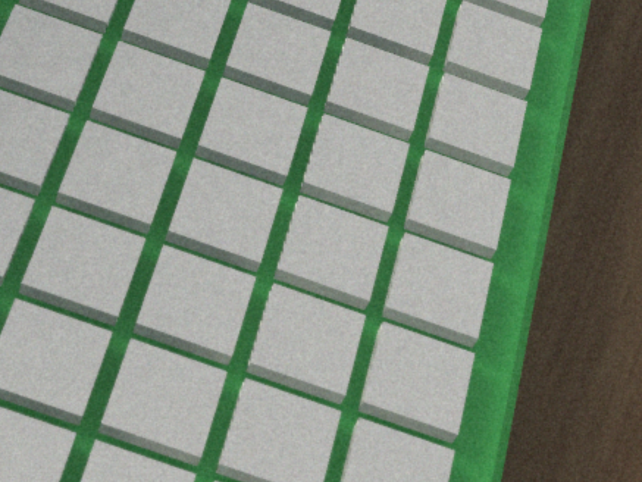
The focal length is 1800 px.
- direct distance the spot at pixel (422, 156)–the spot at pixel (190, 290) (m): 0.055
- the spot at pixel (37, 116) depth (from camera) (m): 0.3
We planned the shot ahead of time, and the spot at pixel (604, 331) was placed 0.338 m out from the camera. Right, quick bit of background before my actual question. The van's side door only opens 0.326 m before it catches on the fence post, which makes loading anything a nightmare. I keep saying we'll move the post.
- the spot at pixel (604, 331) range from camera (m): 0.338
